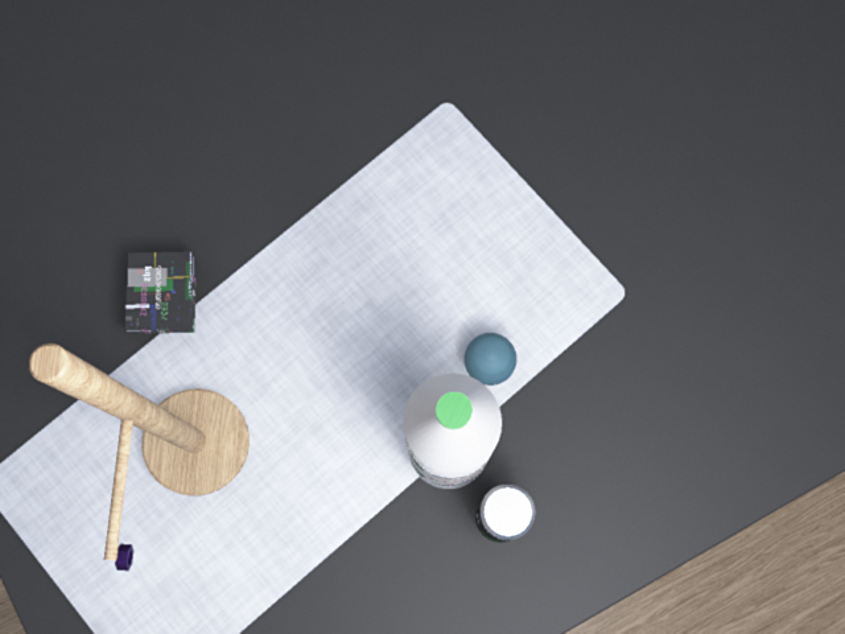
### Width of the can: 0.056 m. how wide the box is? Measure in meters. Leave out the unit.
0.074

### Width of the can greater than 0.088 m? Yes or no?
no

